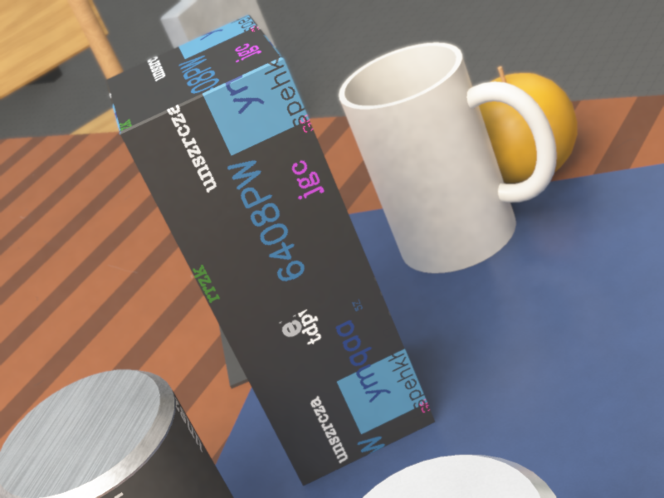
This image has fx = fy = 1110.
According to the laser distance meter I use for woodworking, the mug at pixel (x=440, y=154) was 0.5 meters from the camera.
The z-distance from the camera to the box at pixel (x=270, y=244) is 0.394 meters.
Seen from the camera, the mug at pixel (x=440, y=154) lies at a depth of 0.5 meters.
